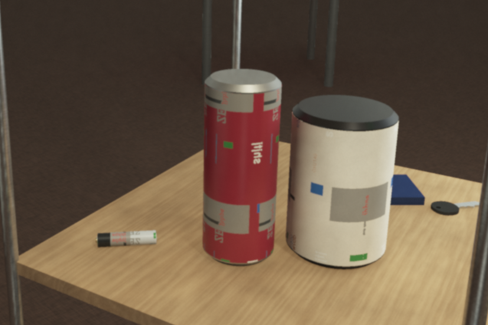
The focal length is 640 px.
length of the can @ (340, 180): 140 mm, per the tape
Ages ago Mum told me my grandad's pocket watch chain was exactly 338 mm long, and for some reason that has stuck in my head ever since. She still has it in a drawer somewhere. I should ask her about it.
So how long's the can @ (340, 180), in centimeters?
14

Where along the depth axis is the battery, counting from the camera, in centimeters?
53.9

